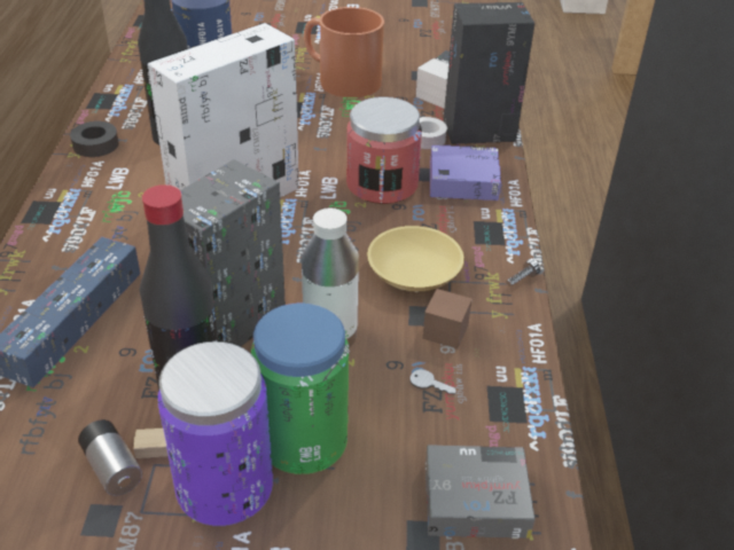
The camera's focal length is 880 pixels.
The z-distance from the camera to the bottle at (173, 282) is 71.3 cm.
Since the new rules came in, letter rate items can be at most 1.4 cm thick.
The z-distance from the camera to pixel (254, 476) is 69.9 cm.
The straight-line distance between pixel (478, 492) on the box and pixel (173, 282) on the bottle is 30.3 cm.
